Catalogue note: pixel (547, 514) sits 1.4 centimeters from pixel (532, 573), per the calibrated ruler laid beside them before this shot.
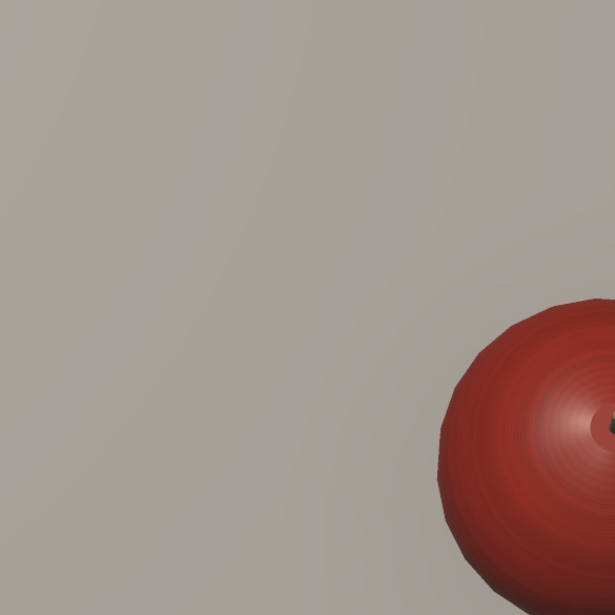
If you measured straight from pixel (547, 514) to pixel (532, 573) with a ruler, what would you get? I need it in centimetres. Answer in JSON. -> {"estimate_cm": 1.4}
